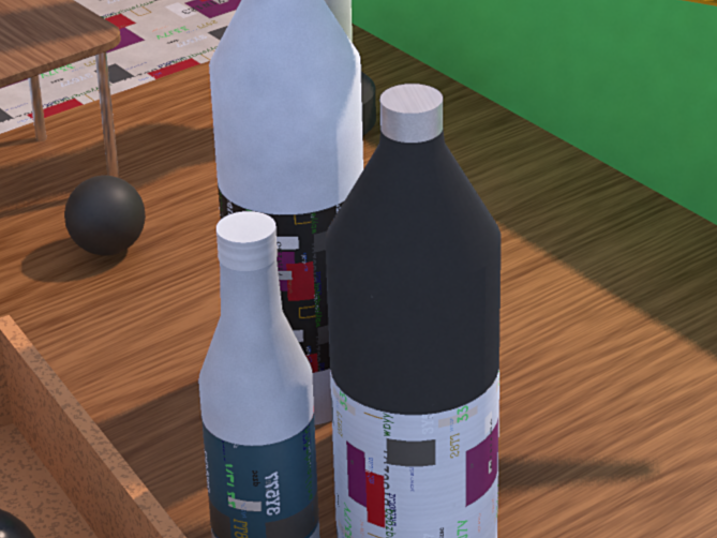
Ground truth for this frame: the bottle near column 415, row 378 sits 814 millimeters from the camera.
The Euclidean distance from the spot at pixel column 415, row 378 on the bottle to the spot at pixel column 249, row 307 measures 79 millimeters.
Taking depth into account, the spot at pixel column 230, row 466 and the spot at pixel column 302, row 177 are 155 millimeters apart.
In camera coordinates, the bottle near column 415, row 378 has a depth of 814 millimeters.
